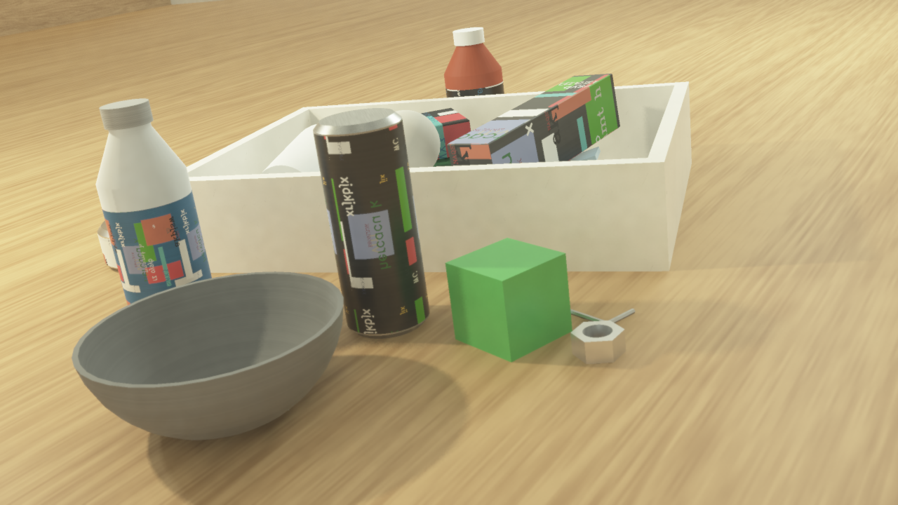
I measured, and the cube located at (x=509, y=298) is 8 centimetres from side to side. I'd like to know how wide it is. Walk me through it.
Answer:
Actual size = 8.0 cm (your figure)
There's nothing to calculate: the width is 8.0 cm.
